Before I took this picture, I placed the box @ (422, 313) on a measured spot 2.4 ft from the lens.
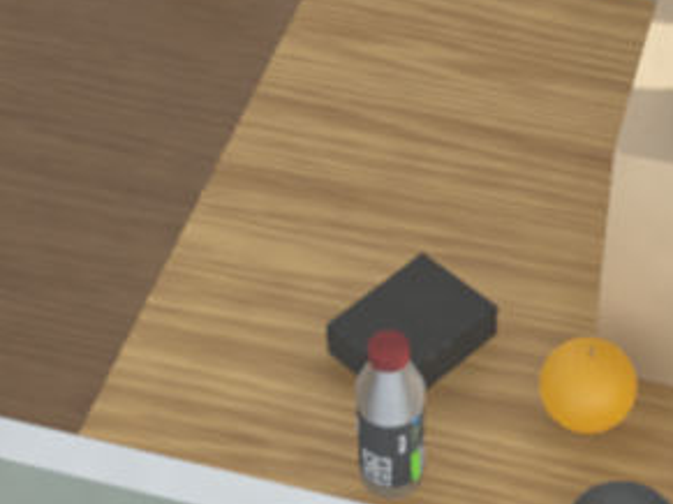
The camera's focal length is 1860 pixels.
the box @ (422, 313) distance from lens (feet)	2.4
